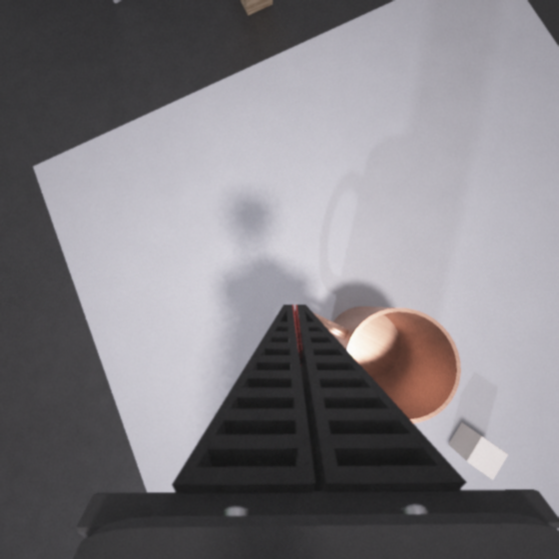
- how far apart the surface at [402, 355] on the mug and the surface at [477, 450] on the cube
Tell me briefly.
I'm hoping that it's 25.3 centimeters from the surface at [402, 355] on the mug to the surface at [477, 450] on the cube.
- Estimated: 11.1 centimeters.
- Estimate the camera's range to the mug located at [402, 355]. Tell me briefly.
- Close to 27.4 centimeters.
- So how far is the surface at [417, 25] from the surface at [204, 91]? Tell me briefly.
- Looks like 30.7 centimeters.
